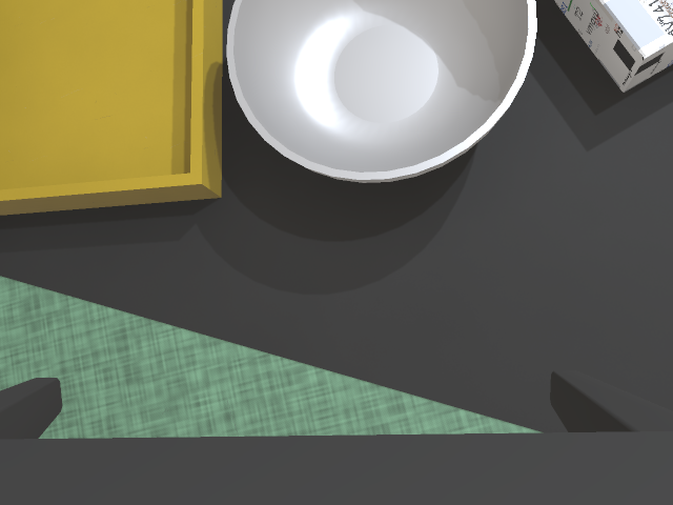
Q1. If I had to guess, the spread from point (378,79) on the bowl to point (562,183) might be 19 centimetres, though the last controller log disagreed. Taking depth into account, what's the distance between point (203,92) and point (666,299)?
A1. About 21.3 centimetres apart.

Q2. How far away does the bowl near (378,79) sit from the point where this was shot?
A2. 28.4 centimetres or so.

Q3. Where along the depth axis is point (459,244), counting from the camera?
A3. 26.8 centimetres or so.

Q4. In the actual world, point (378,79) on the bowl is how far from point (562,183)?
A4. The distance is about 9.3 centimetres.

